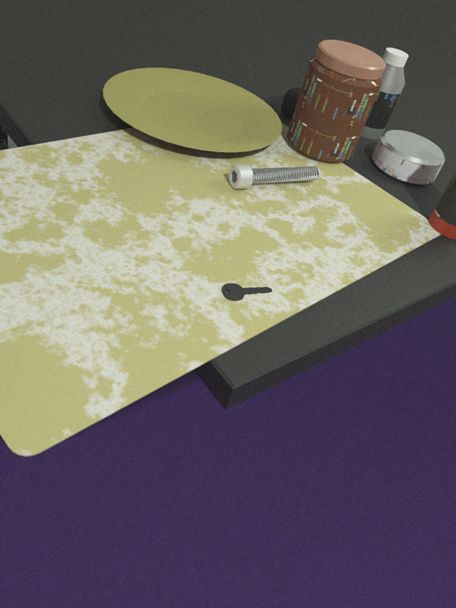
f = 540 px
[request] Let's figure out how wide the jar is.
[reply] About 8.3 cm.
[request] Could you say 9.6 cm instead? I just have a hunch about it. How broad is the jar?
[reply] About 8.3 cm.
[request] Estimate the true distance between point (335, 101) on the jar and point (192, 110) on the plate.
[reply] About 18 cm.
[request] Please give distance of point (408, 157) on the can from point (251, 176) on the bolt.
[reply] About 21.8 cm.
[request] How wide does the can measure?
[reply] About 8.2 cm.
